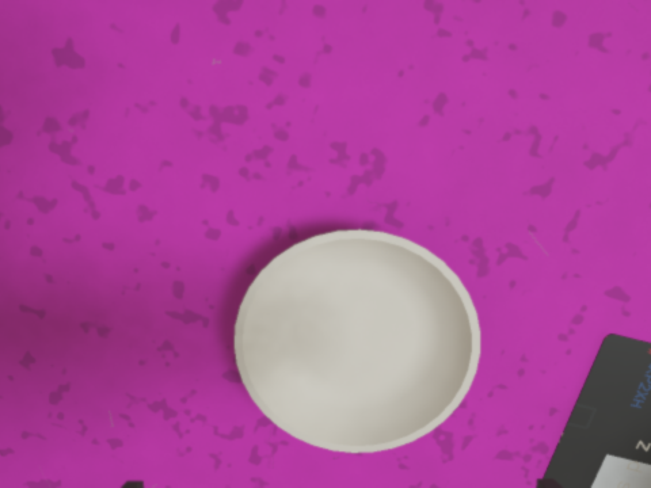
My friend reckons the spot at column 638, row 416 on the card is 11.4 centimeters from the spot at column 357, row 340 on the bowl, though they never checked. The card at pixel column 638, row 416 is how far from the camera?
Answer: around 22.1 centimeters
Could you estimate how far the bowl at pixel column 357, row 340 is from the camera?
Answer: around 21.3 centimeters
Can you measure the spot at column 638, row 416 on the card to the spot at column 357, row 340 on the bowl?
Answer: around 12 centimeters
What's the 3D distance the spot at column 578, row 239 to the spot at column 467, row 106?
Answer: around 6.5 centimeters
